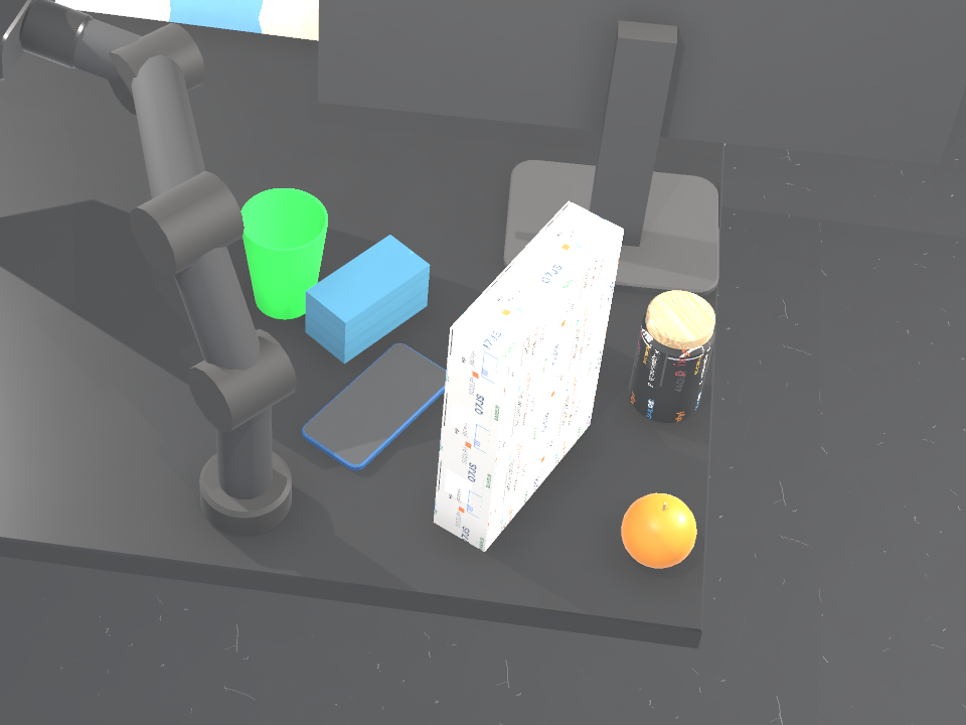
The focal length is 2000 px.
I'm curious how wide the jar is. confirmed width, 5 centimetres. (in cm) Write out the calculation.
Physical span ~ 5.0 cm (your figure)
Answer: 5.0 cm
